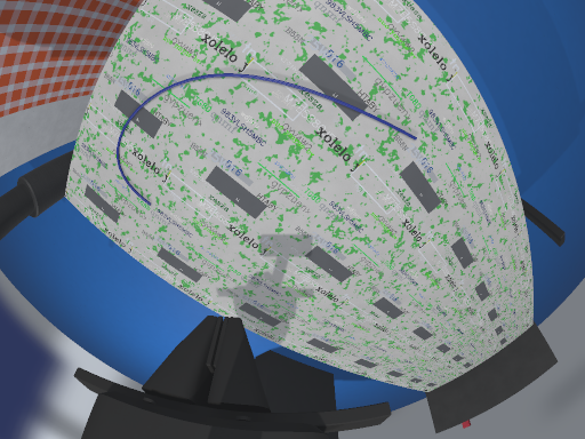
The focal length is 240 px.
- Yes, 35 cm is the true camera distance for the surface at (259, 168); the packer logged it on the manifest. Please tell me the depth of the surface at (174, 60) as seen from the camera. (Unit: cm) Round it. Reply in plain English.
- 26 cm from the camera.
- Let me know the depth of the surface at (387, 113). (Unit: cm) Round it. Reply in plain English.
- 30 cm.
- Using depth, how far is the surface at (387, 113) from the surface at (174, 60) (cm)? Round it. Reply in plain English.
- It comes to 33 cm.
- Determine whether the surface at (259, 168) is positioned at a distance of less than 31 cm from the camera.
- no
